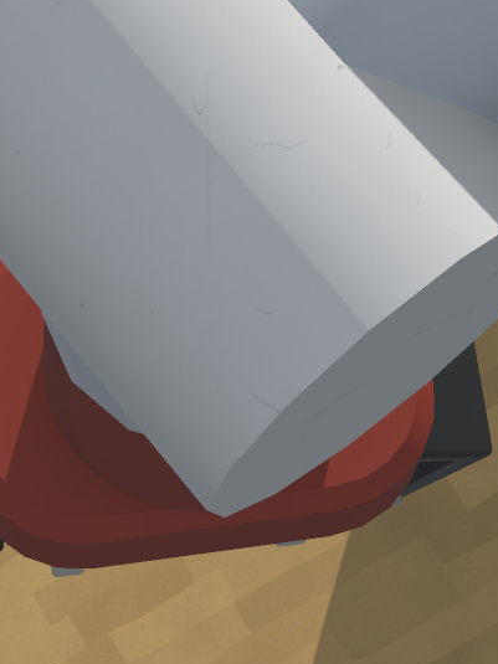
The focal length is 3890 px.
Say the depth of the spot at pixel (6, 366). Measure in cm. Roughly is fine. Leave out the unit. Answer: 72
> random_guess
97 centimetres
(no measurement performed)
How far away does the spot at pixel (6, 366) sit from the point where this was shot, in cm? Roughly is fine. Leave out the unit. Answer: 72
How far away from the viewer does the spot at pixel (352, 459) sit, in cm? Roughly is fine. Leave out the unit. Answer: 71
